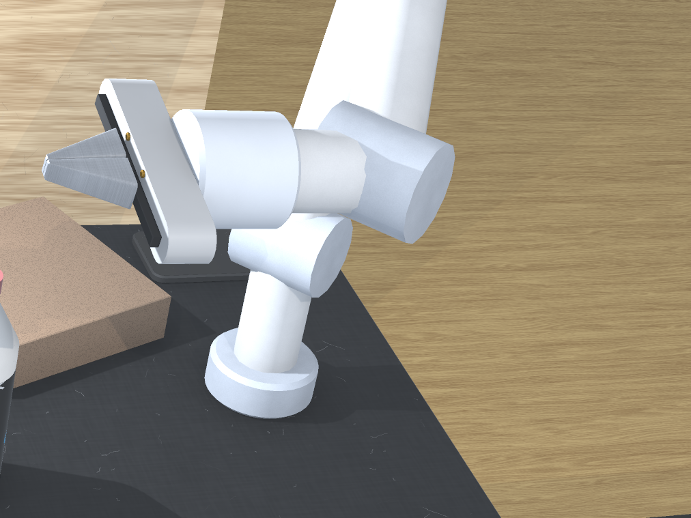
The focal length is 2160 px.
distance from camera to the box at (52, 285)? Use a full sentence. The camera is separated from the box at (52, 285) by 179 cm.
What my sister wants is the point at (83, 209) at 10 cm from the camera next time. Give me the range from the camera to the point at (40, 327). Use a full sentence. Along the camera's viewing axis, the point at (40, 327) is 173 cm out.
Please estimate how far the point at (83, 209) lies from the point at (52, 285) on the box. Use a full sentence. Taking depth into account, the point at (52, 285) on the box and the point at (83, 209) are 58 cm apart.
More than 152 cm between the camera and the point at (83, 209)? Yes
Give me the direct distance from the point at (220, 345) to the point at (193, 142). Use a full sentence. Going straight from the point at (220, 345) to the point at (193, 142) covers 50 cm.
